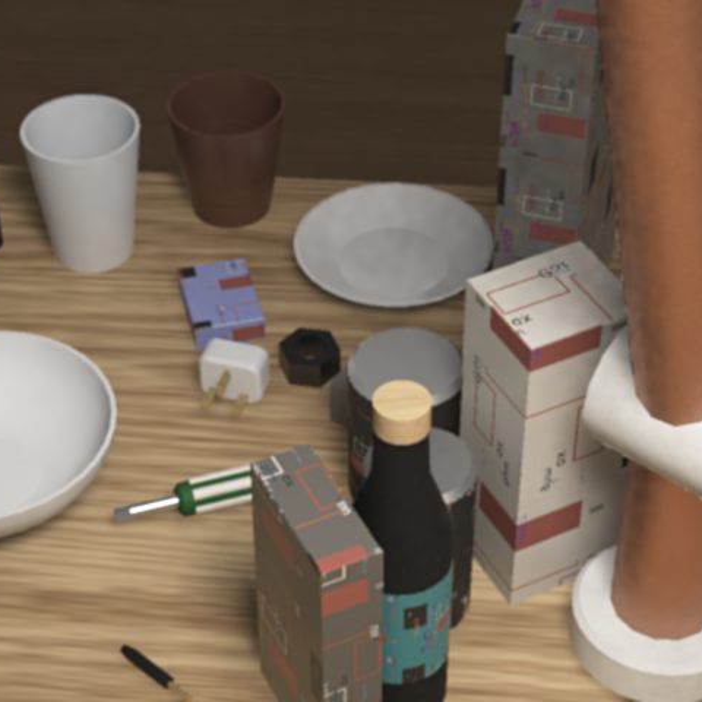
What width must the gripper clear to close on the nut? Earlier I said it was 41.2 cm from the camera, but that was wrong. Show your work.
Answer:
Depth ≈ 131.1 cm
Edge pixels: (280, 357), (340, 357)
Apparent size = 340 - 280 = 60 px
Focal length ≈ 1890 px
Actual size = depth × apparent size / focal length = 131.1 × 60 / 1890 = 4.2 cm
